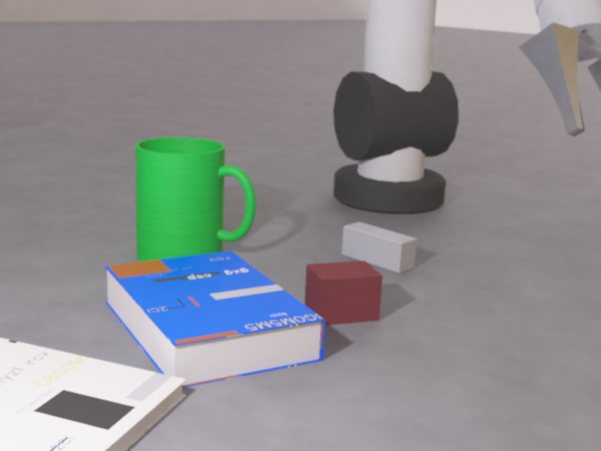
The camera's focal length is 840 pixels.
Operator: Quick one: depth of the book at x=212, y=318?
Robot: Approximately 612 millimetres
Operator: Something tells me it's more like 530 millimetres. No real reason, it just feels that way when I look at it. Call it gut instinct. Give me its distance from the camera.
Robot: Approximately 612 millimetres
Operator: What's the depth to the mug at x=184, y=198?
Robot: Approximately 789 millimetres
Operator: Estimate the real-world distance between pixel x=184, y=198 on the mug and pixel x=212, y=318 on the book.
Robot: Approximately 205 millimetres
